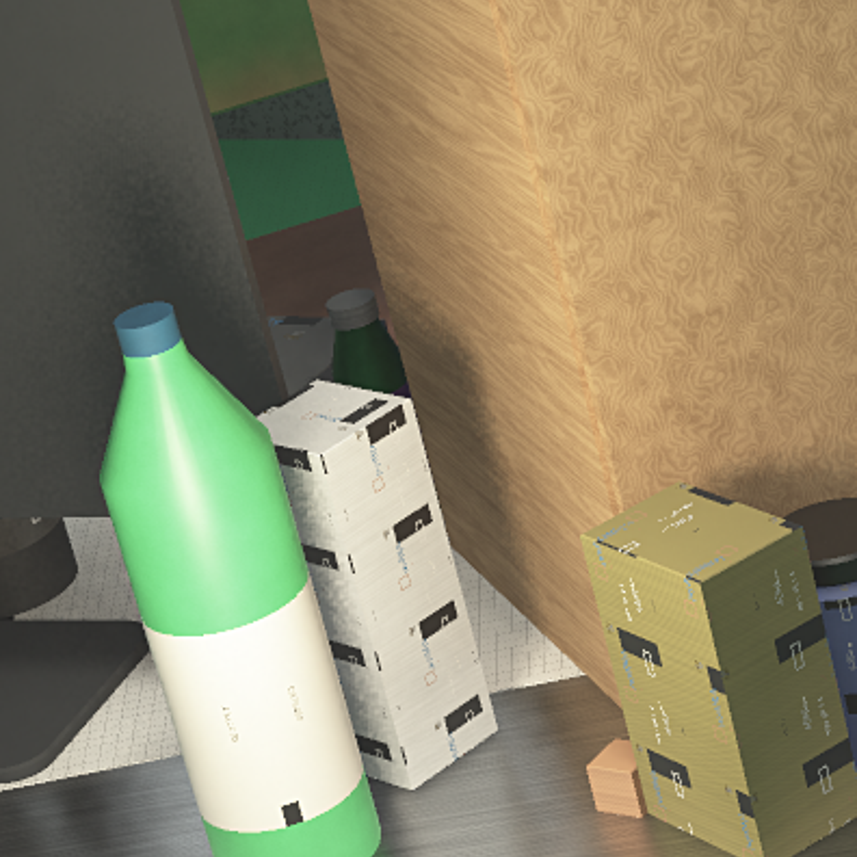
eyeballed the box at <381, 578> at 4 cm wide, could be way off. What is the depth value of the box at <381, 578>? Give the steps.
Actual size ~ 7.3 cm
Edges: (319, 598), (450, 559)
Size in pixels = sqrt((450 - 319)**2 + (598 - 559)**2) = 137 px
Focal length ~ 3750 px
Depth = focal length * actual size / size in pixels = 3750 * 7.3 / 137 = 199.8 cm
